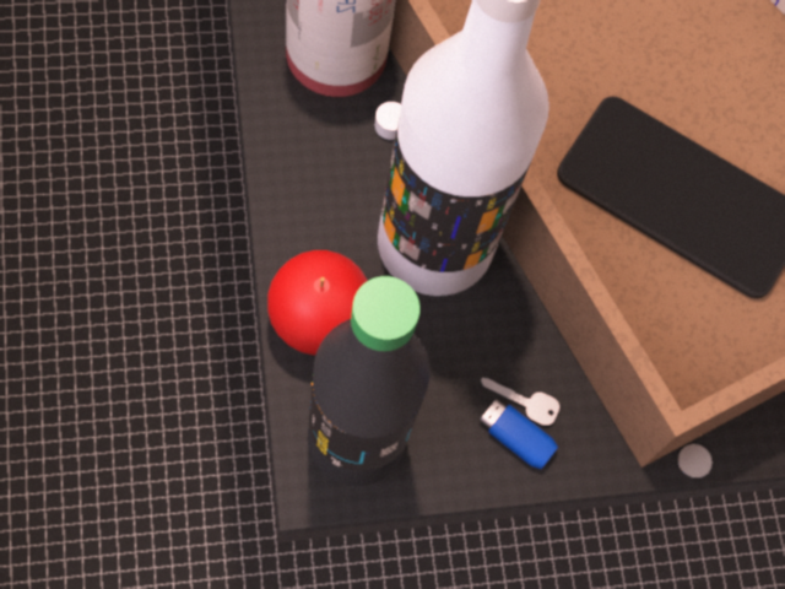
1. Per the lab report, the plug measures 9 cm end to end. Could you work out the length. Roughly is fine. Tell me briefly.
It's 9 cm, as stated.
